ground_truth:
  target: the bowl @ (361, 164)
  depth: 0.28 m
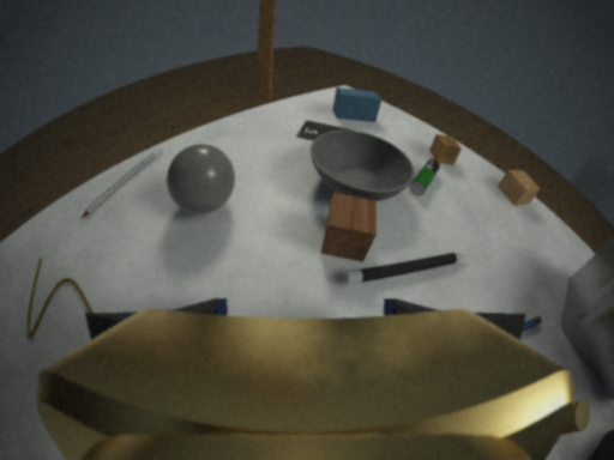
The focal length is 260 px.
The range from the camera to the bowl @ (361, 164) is 0.28 m.
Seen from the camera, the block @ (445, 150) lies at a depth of 0.303 m.
